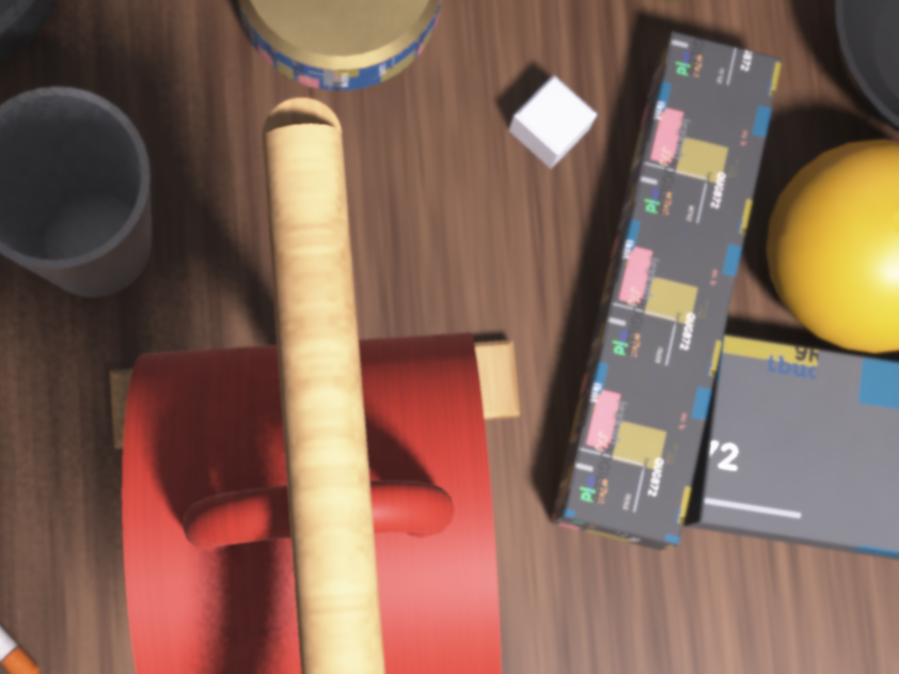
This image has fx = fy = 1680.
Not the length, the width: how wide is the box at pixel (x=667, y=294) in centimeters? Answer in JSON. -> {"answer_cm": 4.9}
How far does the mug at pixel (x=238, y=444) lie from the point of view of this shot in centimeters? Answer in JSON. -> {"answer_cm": 35.8}
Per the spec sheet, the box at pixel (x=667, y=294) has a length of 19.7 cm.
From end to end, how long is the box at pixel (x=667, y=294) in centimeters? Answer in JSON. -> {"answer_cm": 19.7}
